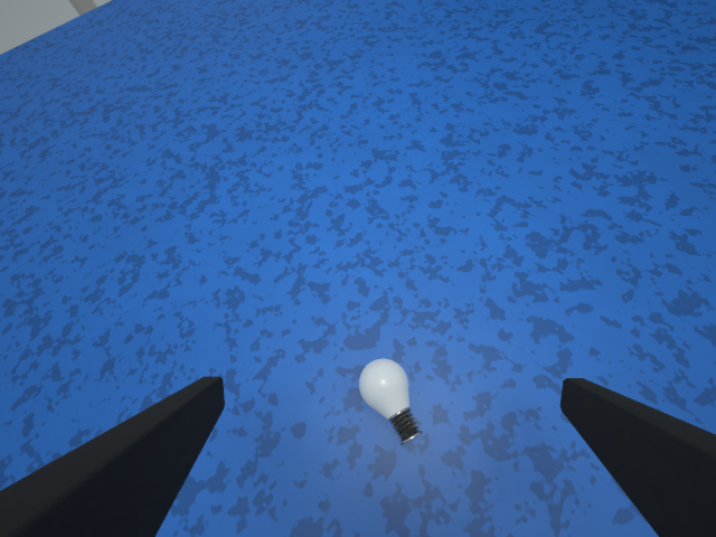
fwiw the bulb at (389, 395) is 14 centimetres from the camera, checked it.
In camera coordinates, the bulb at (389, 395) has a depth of 14 centimetres.
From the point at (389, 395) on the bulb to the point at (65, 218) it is 30 centimetres.
